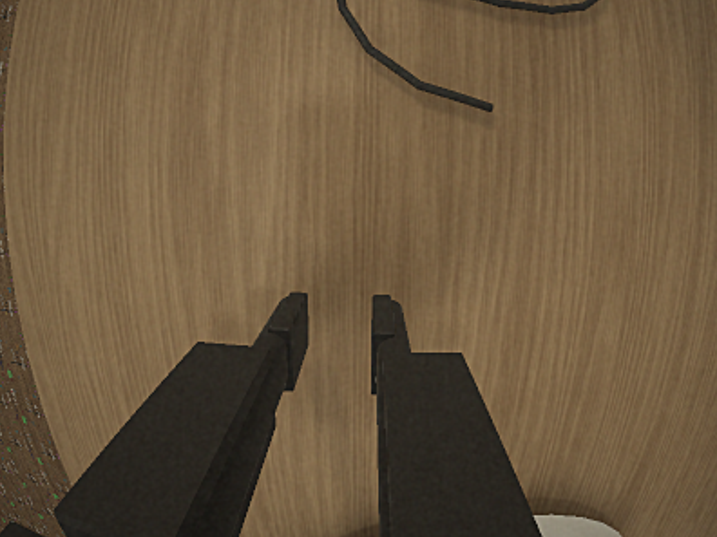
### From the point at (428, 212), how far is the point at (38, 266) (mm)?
Around 187 millimetres, point to point.

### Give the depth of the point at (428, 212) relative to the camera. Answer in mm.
The camera is 158 millimetres from the point at (428, 212).

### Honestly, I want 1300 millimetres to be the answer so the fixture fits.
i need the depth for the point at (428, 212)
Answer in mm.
The point at (428, 212) sits about 158 millimetres away.

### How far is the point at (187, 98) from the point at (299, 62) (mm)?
I'd say 48 millimetres.

